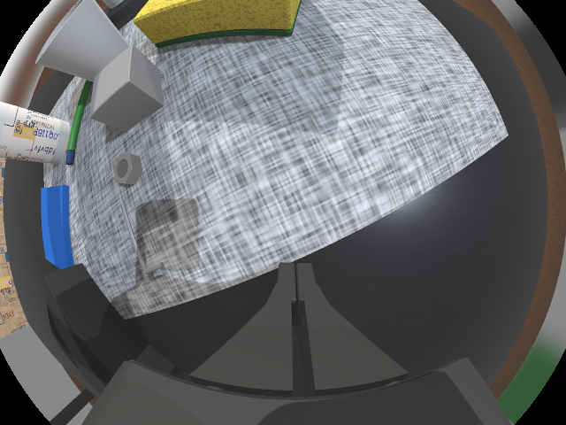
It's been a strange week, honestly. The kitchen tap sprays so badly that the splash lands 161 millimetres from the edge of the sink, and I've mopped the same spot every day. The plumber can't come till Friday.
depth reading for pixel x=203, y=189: 102 millimetres
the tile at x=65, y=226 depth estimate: 105 millimetres
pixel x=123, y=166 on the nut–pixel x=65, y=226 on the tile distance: 116 millimetres
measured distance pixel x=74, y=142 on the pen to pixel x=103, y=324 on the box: 168 millimetres
